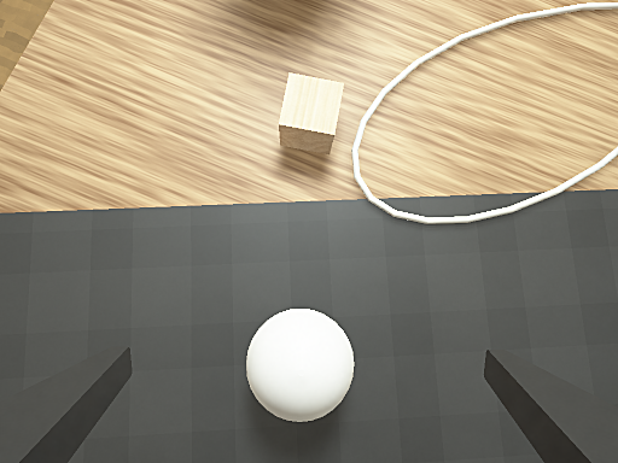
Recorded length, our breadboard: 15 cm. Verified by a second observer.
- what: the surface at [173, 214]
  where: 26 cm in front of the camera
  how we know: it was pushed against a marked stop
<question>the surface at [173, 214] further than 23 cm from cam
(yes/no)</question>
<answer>yes</answer>
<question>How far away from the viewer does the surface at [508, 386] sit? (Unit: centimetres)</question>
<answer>about 14 cm</answer>
